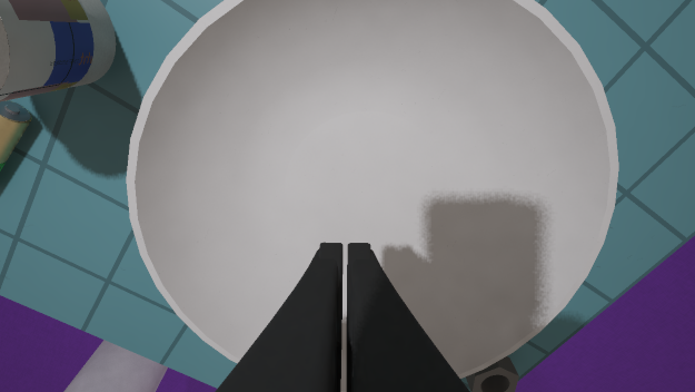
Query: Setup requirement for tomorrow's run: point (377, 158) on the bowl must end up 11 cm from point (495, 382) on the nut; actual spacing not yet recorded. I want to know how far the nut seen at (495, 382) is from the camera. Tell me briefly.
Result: Around 22.7 cm.
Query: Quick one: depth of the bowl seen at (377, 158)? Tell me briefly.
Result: Around 17 cm.
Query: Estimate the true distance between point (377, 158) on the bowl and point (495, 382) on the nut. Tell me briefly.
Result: Around 16.4 cm, point to point.
